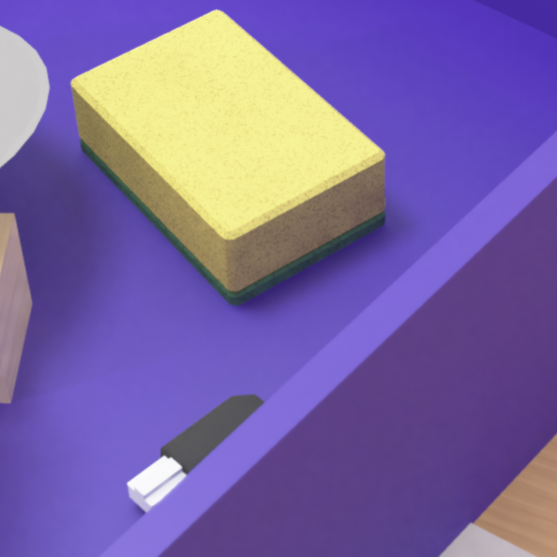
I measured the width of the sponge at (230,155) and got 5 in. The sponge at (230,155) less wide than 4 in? No
